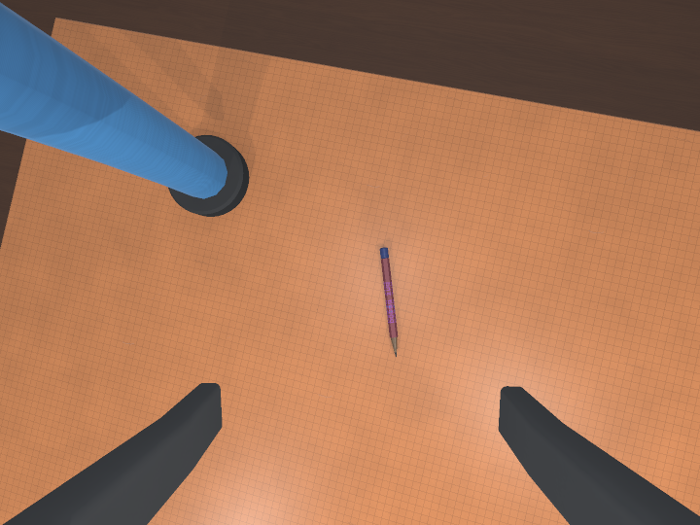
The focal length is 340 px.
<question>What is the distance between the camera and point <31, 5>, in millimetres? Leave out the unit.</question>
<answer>1275</answer>
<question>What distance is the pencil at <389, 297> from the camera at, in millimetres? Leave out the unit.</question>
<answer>370</answer>
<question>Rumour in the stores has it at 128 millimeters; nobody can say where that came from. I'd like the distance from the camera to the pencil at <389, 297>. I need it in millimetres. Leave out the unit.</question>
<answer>370</answer>
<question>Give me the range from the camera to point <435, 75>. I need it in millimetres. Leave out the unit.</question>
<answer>1138</answer>
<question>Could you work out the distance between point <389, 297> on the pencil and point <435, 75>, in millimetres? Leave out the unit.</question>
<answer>1043</answer>
